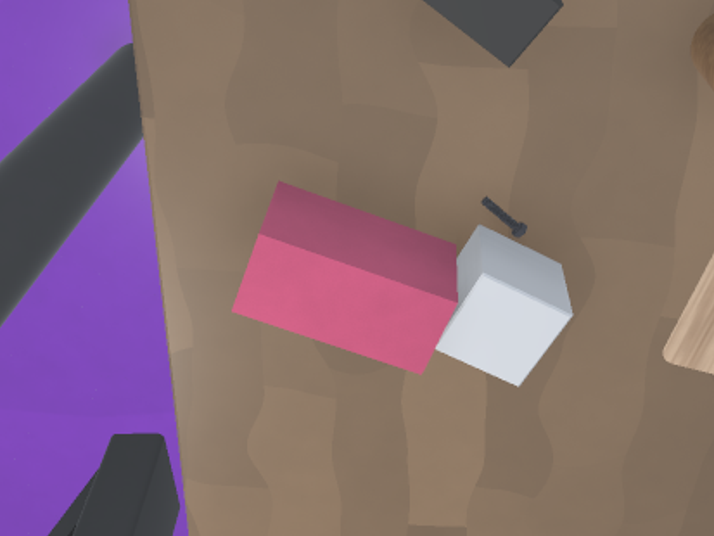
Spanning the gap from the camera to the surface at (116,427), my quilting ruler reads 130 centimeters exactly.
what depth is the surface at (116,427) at 130 centimeters
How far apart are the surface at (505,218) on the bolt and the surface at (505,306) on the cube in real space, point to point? ~4.6 centimeters
